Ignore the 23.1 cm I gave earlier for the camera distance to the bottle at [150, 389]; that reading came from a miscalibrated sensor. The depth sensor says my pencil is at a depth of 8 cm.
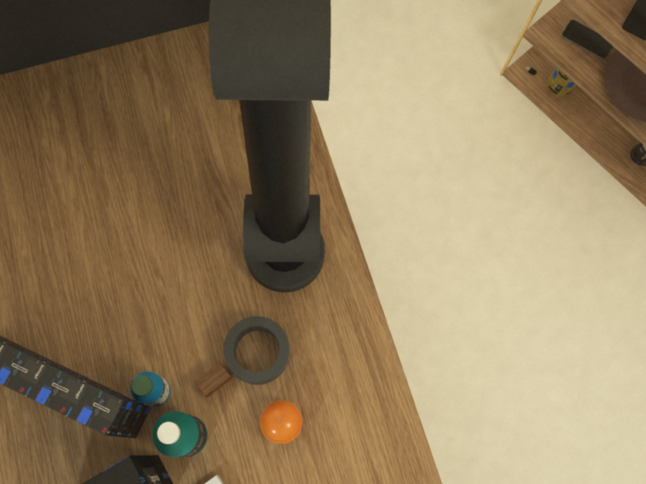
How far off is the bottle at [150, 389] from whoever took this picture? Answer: 109.7 cm, roughly.
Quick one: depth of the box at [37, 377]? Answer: It's about 101.5 cm away.
